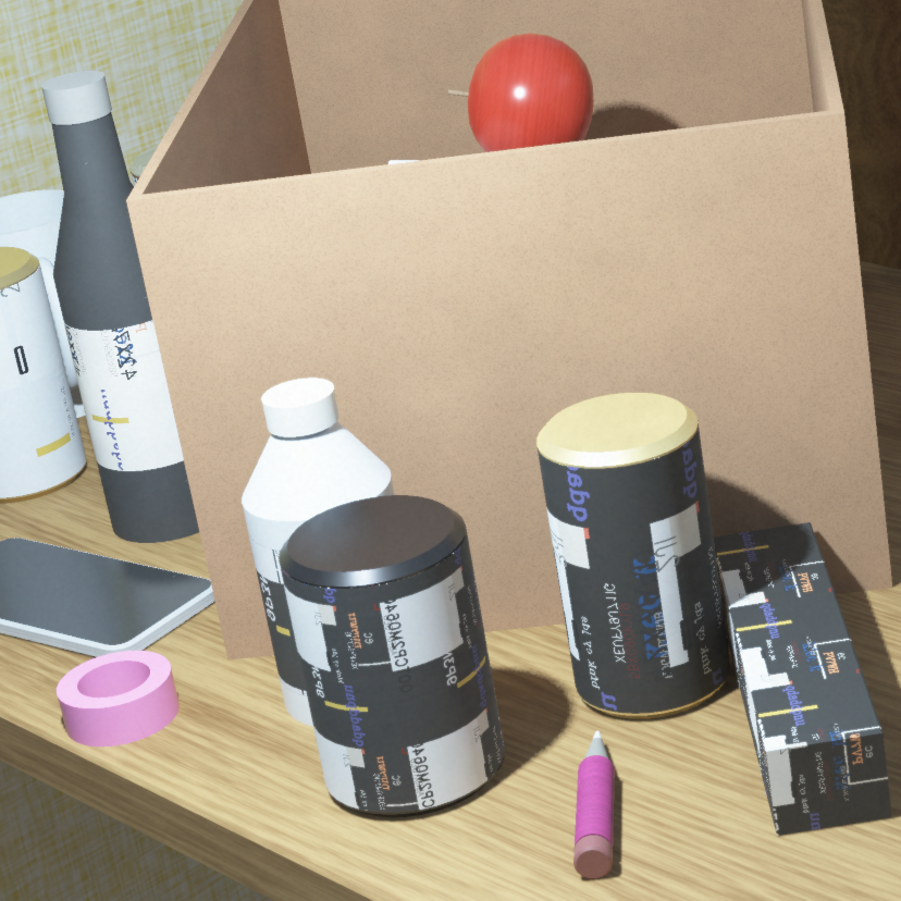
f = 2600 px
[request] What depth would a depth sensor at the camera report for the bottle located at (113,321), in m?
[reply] 1.251
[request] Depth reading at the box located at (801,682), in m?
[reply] 1.009
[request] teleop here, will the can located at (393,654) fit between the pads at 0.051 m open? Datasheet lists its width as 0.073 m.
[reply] No
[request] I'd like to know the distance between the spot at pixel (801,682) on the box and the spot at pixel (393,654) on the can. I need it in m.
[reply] 0.159
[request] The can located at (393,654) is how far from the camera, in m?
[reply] 1.004
